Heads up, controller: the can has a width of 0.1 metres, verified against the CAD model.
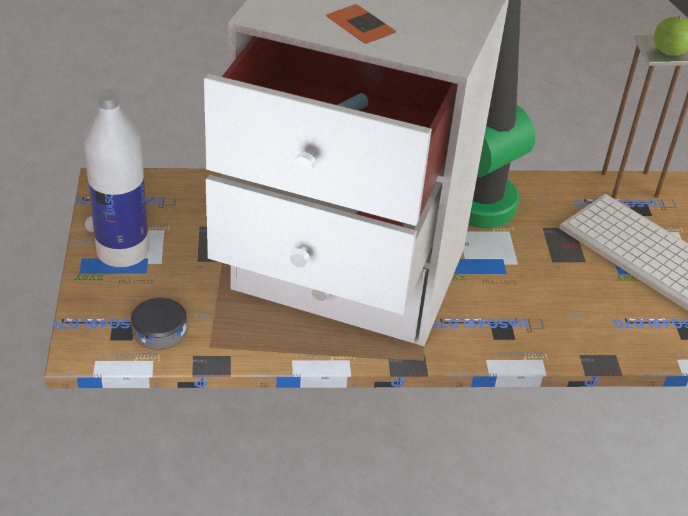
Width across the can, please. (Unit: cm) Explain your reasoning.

True span = 10.0 cm, as given
No estimate is needed, so the answer is 10.0 cm.
